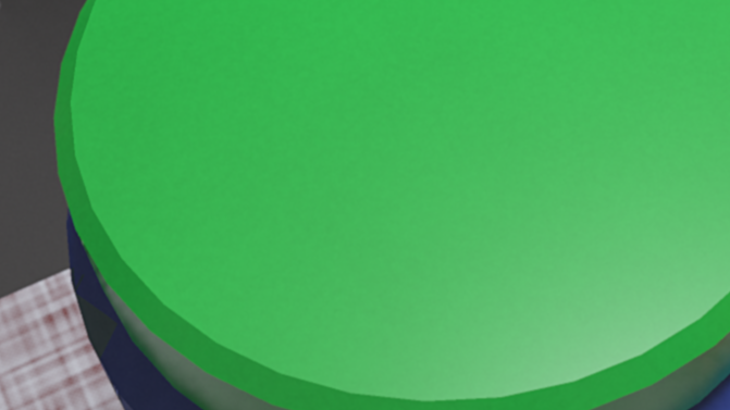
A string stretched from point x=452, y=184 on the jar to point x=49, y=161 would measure 16.4 centimetres.
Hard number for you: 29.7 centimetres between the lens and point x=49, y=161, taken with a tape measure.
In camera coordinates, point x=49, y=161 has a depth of 29.7 centimetres.
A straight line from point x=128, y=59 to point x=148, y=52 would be 0.2 centimetres long.
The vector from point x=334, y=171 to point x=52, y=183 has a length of 16.5 centimetres.
